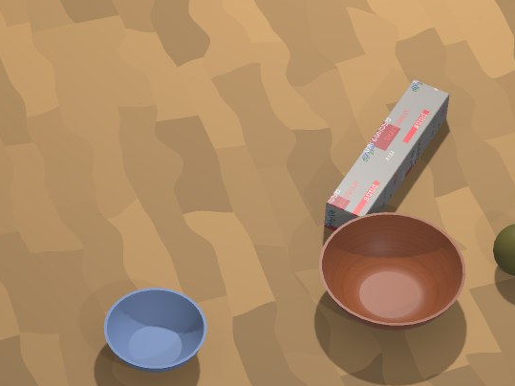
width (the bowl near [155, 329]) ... 0.1 m
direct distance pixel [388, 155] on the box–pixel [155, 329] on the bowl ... 0.33 m
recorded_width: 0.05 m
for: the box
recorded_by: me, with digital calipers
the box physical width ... 0.05 m
